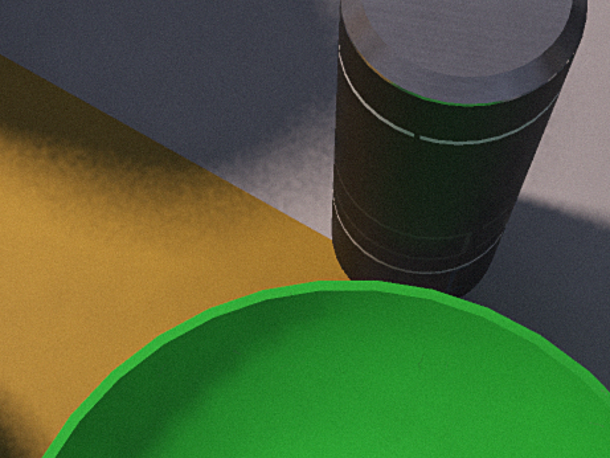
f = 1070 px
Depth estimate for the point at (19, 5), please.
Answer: 39.2 cm.
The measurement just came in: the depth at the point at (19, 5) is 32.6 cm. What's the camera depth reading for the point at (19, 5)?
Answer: 32.6 cm.
